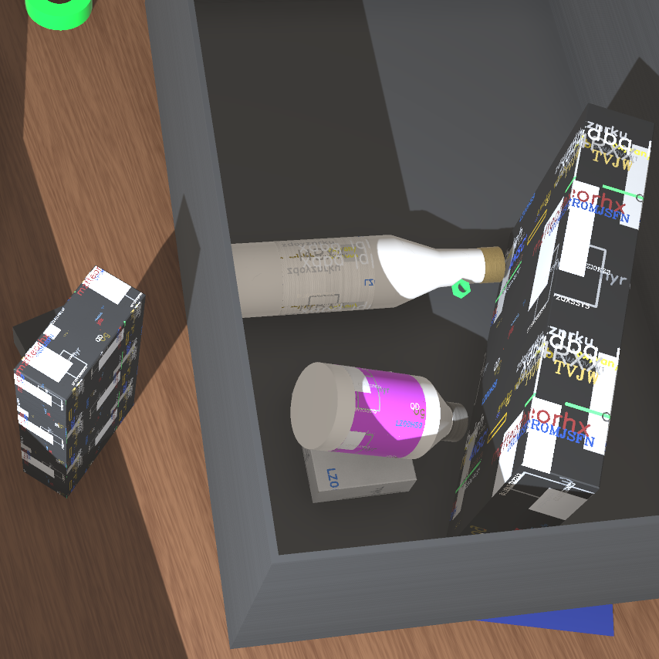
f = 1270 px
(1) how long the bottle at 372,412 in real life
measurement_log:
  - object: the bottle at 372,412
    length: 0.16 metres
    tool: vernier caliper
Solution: That's given as 0.16 metres.
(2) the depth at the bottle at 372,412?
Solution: The camera is 1.05 metres from the bottle at 372,412.
